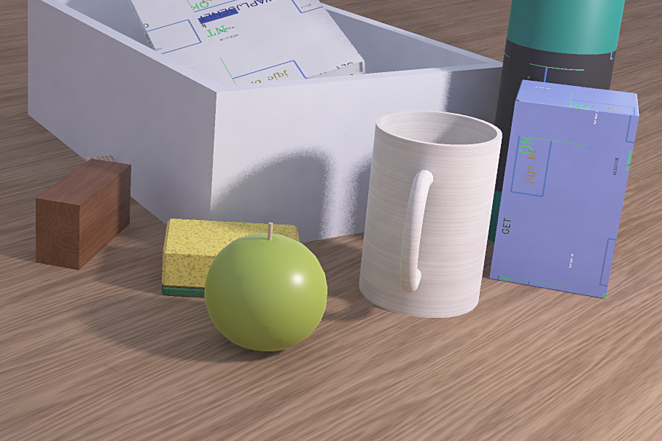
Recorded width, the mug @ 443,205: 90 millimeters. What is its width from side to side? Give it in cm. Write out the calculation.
True span: about 9.0 cm (given)
There's nothing to calculate: the width is 9.0 cm.
